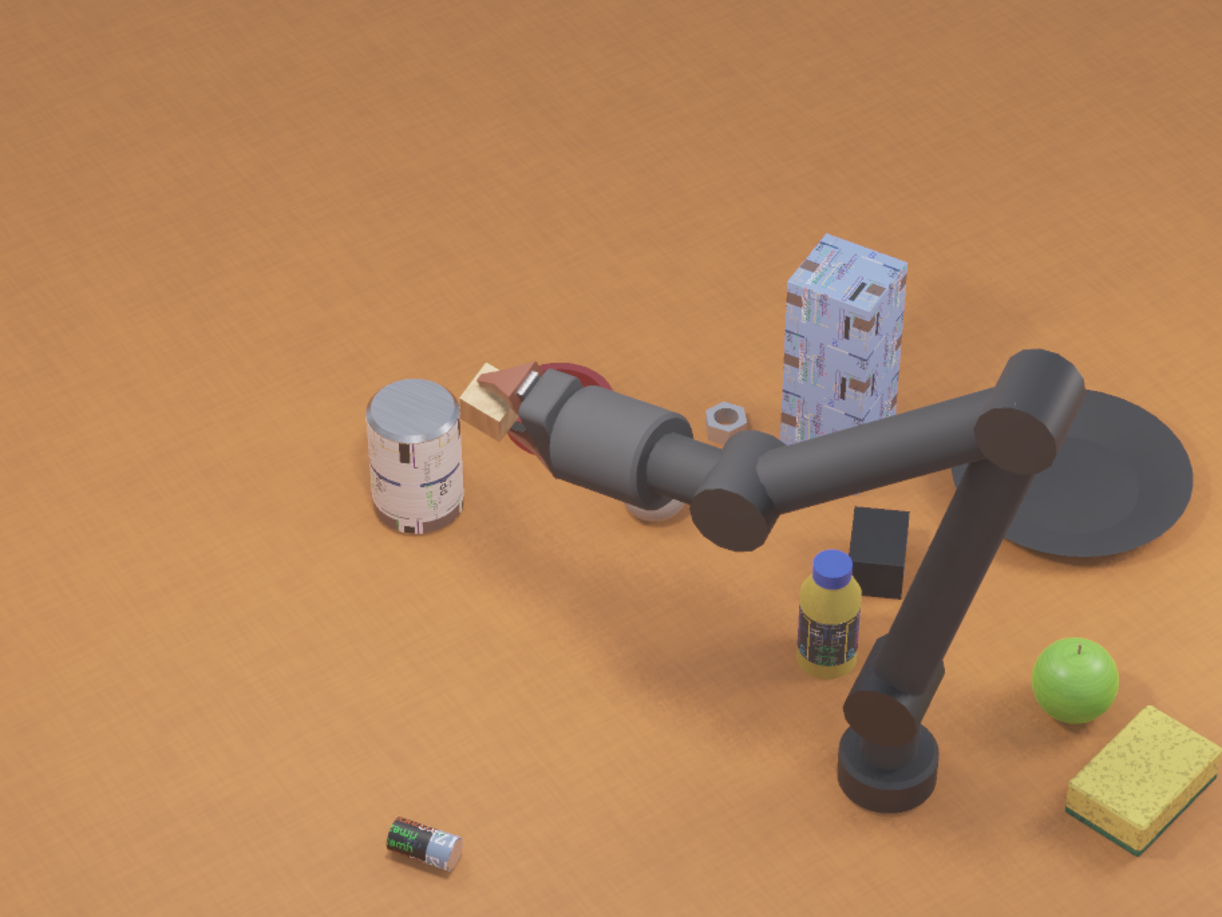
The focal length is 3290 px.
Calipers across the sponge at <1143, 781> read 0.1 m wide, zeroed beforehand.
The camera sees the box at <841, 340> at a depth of 3.46 m.
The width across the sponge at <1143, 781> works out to 0.1 m.
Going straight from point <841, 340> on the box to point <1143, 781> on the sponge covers 0.57 m.
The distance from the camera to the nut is 3.67 m.
